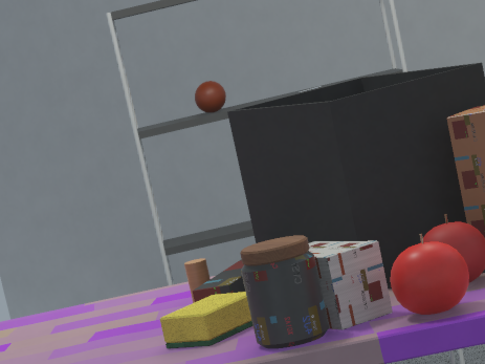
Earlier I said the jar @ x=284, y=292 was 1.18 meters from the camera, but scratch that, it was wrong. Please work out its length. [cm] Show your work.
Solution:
Depth ≈ 167.4 cm
Edges: (272, 239), (295, 346)
Span in pixels = √((295 - 272)² + (346 - 239)²) = 109 px
Focal length ≈ 1640 px
Real span = depth · span in pixels / focal length = 167.4 · 109 / 1640 = 11.1 cm
